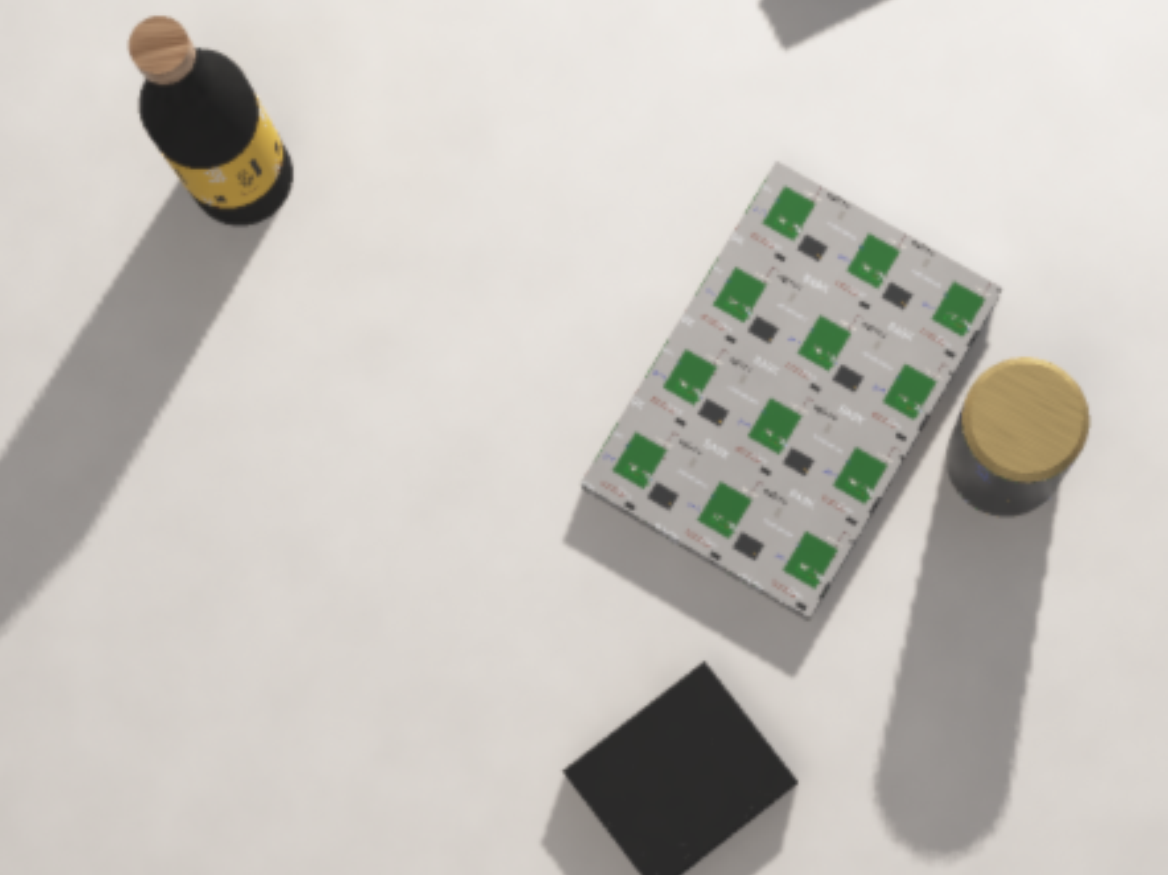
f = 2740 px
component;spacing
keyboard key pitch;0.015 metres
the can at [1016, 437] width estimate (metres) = 0.06
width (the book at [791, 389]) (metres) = 0.14
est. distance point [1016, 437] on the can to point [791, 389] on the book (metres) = 0.16
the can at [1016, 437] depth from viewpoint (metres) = 1.41
